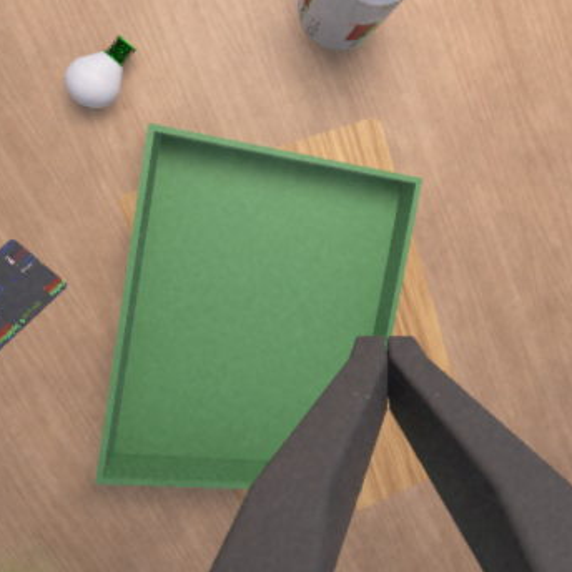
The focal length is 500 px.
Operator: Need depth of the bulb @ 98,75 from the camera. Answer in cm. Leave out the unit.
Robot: 35.6
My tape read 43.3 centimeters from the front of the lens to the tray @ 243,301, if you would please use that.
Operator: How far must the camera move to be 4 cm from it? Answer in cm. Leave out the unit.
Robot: 39.3
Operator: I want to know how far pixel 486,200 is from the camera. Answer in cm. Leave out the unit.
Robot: 43.9
